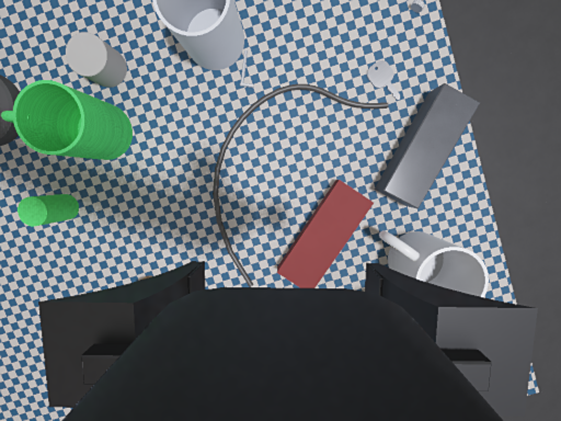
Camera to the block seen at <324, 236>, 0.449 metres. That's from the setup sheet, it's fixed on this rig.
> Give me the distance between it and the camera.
0.449 metres
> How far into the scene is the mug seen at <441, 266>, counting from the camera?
0.477 metres
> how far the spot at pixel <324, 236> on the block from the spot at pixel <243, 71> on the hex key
0.275 metres
